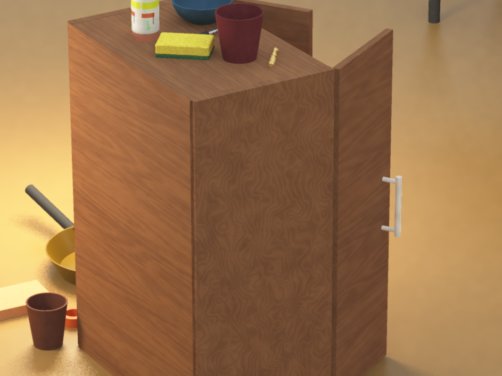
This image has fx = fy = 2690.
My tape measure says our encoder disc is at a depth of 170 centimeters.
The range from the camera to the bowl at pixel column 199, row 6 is 471 centimeters.
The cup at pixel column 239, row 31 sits 446 centimeters from the camera.
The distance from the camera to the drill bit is 449 centimeters.
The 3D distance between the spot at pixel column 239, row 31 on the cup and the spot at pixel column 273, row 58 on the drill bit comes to 8 centimeters.
